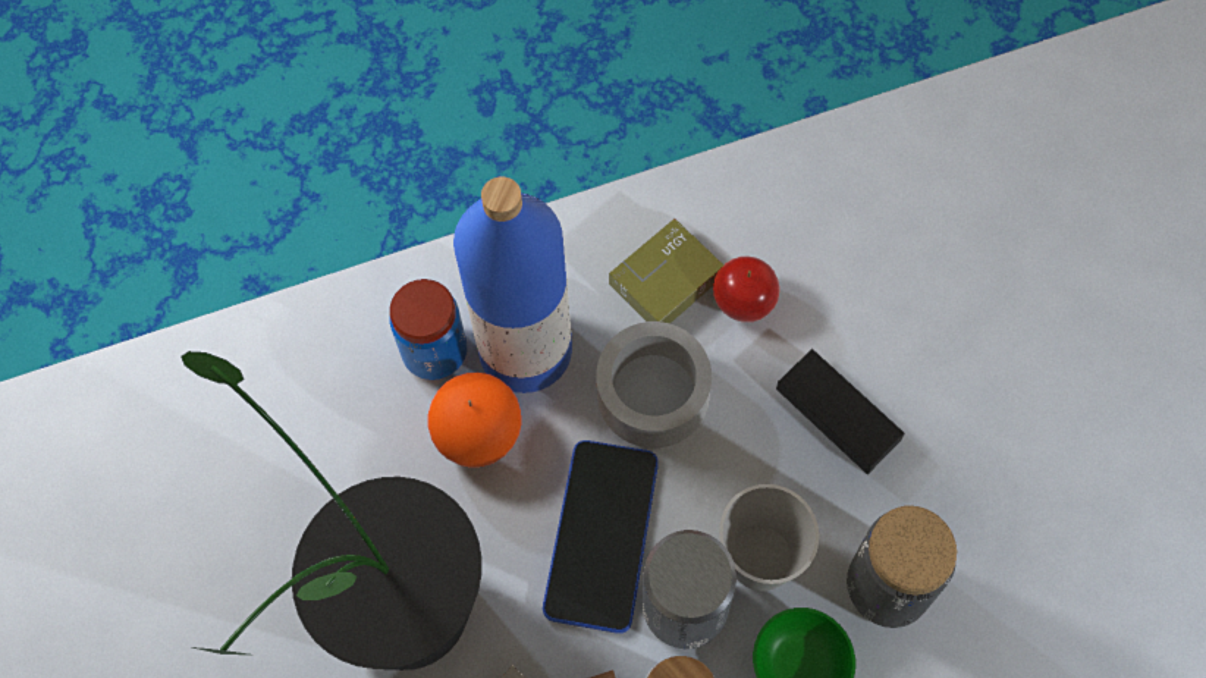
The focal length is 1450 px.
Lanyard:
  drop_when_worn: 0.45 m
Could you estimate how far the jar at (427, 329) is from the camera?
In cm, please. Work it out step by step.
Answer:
Actual span ~ 6.0 cm
Endpoints: (394, 337), (461, 321)
Span in pixels = sqrt((461 - 394)**2 + (337 - 321)**2) = 69 px
Depth = focal length * actual span / span in pixels = 1450 * 6.0 / 69 = 126.1 cm
